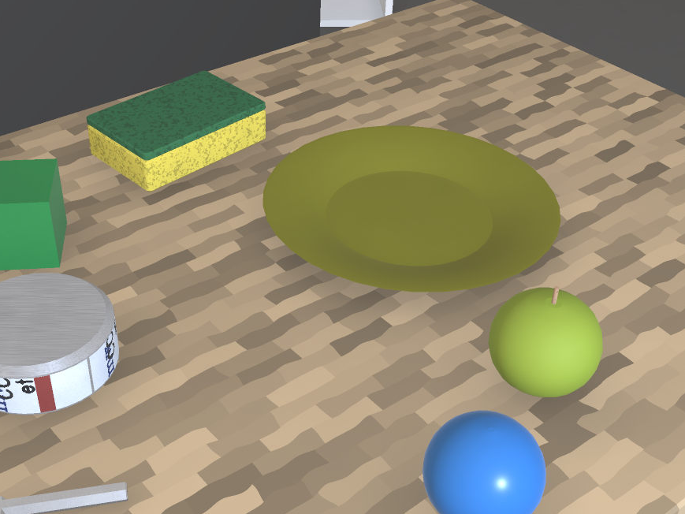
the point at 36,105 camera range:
101.5 cm.
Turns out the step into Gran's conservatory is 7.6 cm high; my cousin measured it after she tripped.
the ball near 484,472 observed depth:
43.4 cm.
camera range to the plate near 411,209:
67.8 cm.
